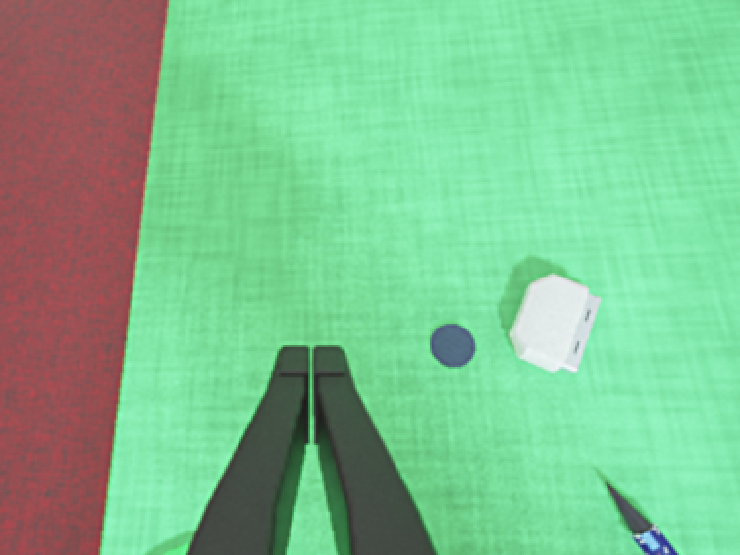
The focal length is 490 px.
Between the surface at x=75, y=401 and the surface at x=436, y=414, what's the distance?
1.14 meters
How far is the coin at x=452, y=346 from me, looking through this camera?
Estimated at 0.23 meters.
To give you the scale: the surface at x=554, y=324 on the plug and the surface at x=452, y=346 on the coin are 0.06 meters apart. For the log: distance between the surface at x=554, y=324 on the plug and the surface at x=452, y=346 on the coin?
Based on your figure, 0.06 meters.
